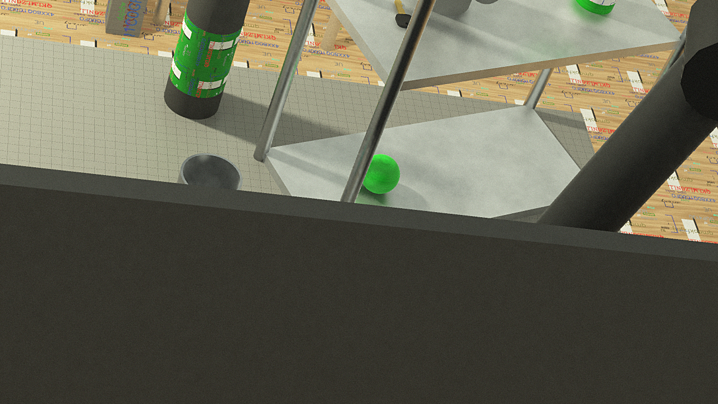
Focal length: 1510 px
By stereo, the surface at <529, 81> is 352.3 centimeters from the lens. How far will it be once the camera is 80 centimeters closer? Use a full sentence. It works out to 272.3 centimeters.
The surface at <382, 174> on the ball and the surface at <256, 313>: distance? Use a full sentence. The Euclidean distance from the surface at <382, 174> on the ball to the surface at <256, 313> measures 82.7 centimeters.
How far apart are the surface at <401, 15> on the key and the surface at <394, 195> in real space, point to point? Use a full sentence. Taking depth into account, the surface at <401, 15> on the key and the surface at <394, 195> are 30.3 centimeters apart.
